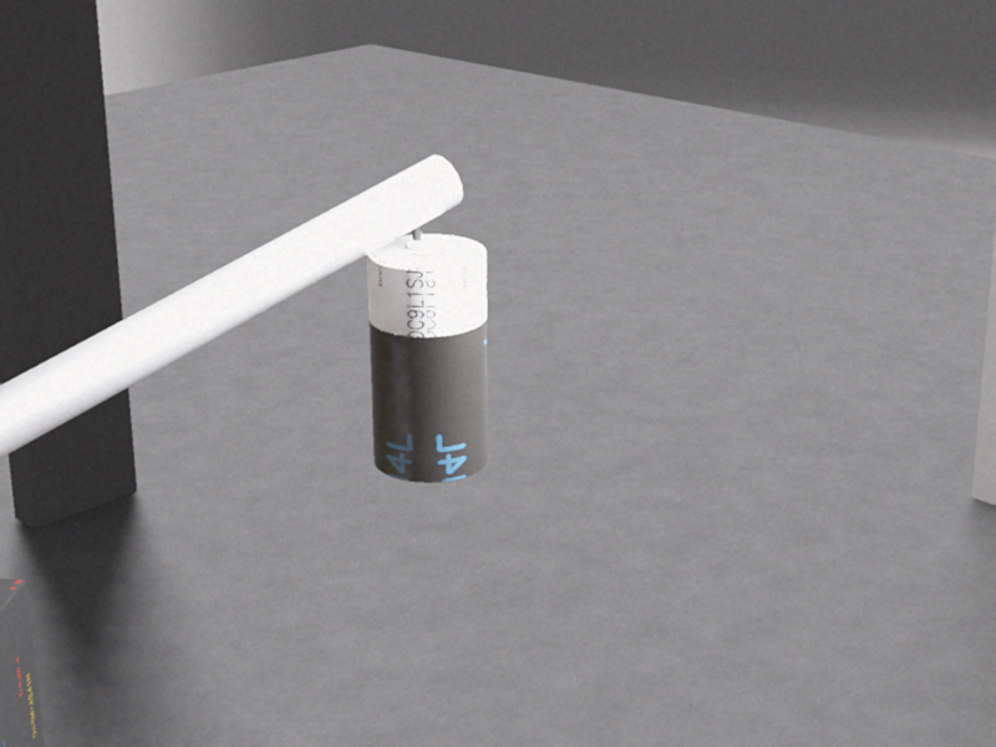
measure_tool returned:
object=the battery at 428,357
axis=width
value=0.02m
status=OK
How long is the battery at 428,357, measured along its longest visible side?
It's 0.043m long.
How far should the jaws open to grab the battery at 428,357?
That's given as 0.02m.
